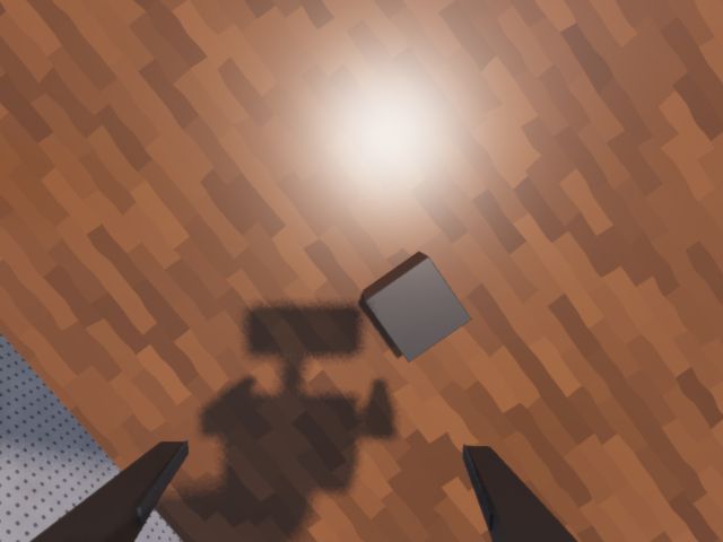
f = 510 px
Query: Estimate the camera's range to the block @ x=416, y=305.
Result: Close to 0.314 metres.
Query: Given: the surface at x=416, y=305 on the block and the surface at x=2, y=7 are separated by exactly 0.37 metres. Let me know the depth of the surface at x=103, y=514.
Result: It's 0.115 metres away.
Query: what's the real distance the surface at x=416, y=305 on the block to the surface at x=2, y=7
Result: Straight line: 0.37 metres.
